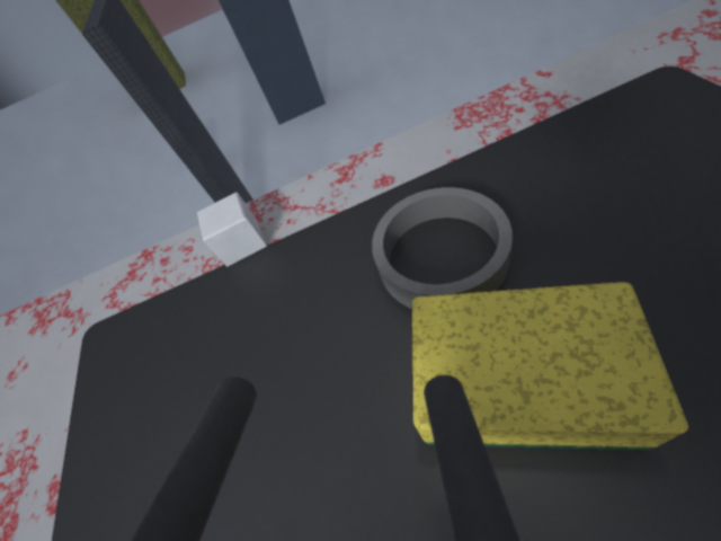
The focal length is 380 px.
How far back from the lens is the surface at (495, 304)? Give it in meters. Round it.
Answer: 0.2 m.
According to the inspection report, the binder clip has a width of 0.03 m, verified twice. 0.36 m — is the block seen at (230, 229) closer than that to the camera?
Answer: Yes.
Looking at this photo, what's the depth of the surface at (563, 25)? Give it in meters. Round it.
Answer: 2.08 m.
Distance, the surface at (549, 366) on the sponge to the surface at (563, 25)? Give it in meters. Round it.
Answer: 2.58 m.
